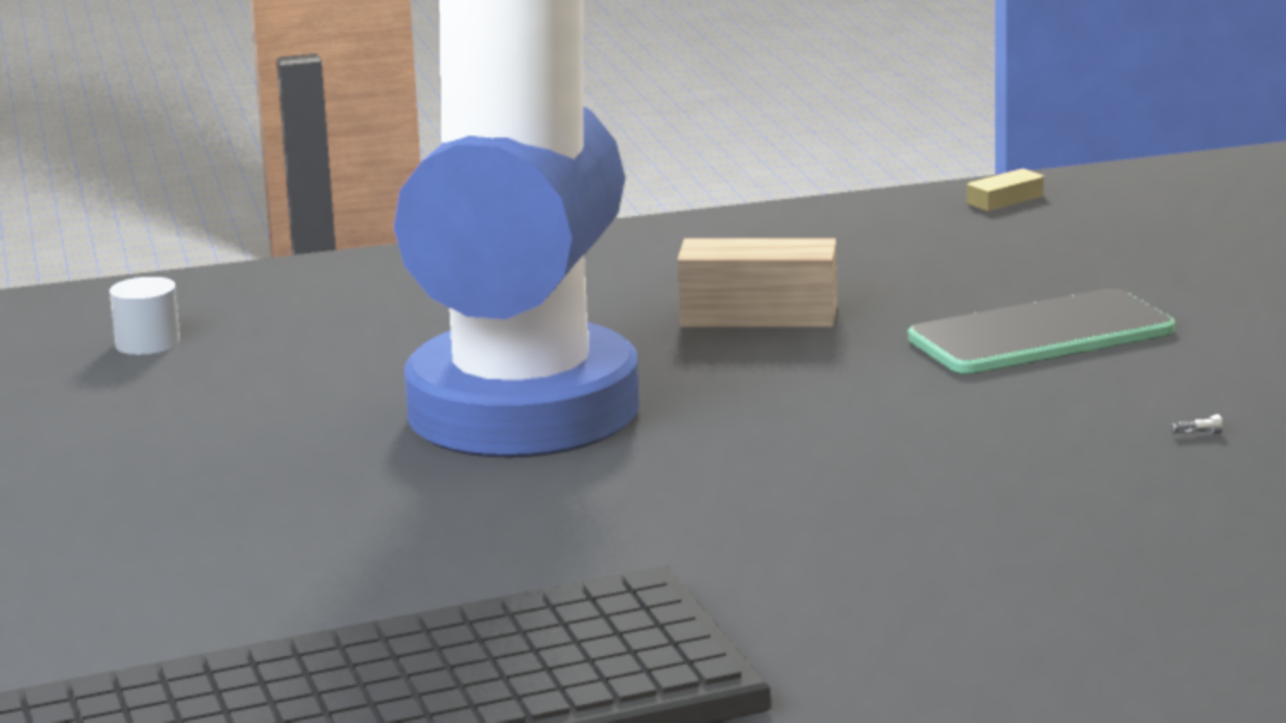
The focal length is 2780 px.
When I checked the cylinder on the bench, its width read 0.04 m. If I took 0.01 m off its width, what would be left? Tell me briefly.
That comes to 0.03 m.
